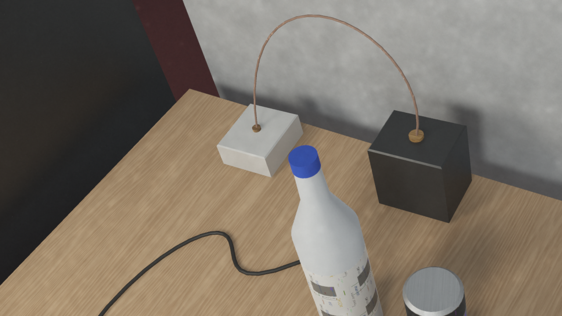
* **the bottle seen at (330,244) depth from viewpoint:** 0.837 m.
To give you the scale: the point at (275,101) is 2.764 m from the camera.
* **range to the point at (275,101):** 2.764 m.
